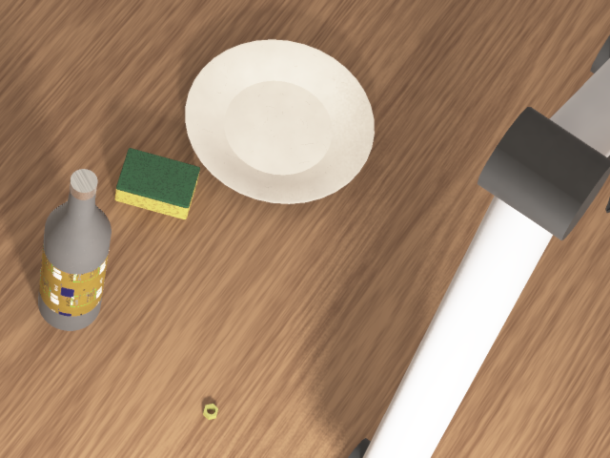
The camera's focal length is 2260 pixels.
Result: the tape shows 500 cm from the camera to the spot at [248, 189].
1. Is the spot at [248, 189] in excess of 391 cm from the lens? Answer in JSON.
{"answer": true}
